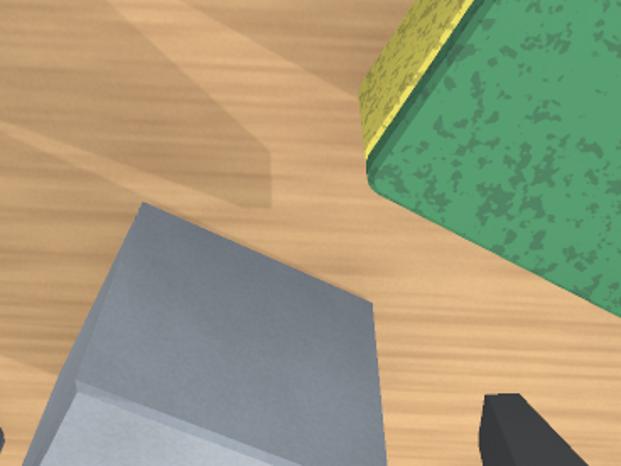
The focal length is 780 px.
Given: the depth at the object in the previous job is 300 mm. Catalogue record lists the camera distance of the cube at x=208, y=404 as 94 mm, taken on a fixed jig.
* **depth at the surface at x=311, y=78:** 110 mm
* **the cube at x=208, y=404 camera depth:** 94 mm
